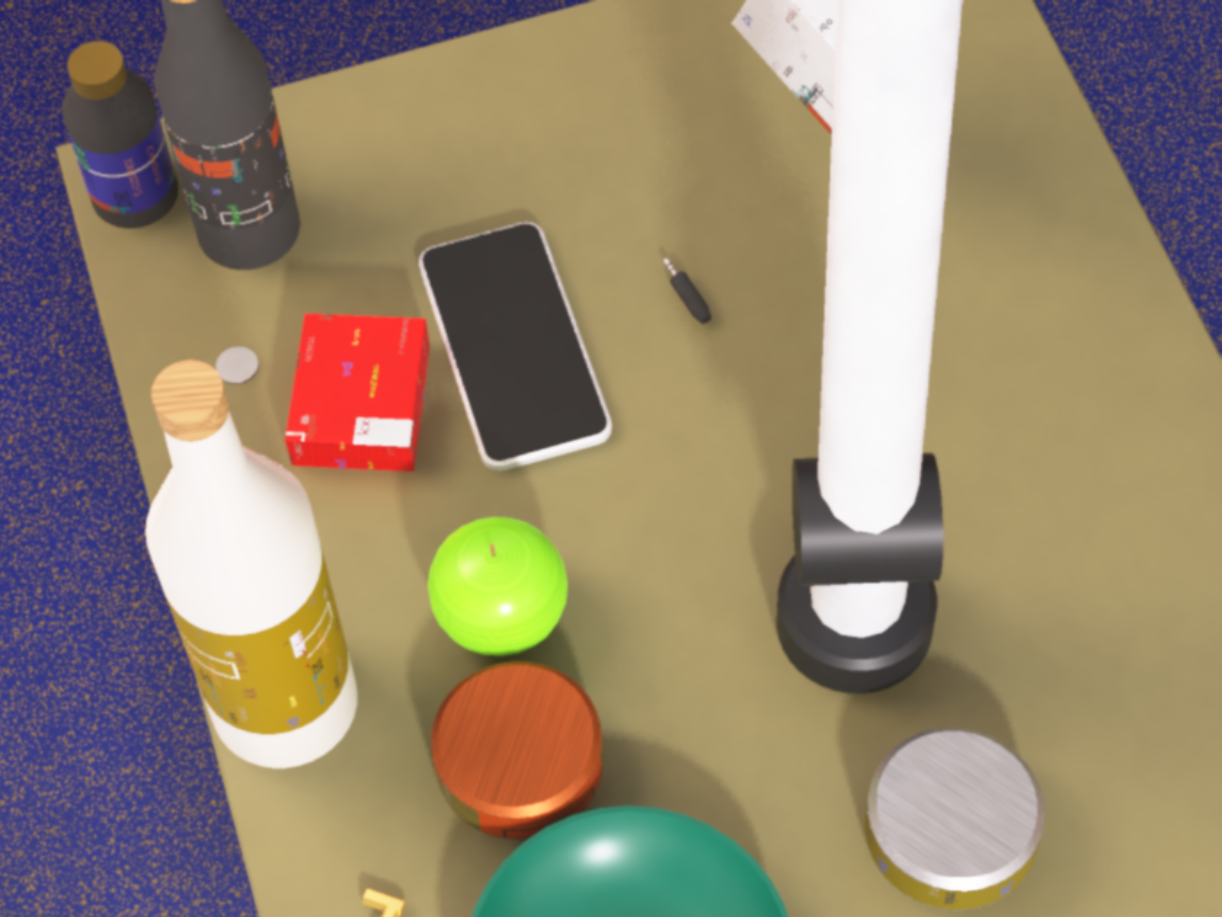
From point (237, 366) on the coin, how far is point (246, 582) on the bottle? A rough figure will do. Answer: around 31 centimetres
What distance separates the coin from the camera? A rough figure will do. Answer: around 147 centimetres
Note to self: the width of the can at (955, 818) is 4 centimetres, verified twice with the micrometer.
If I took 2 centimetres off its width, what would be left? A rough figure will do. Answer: 2 centimetres
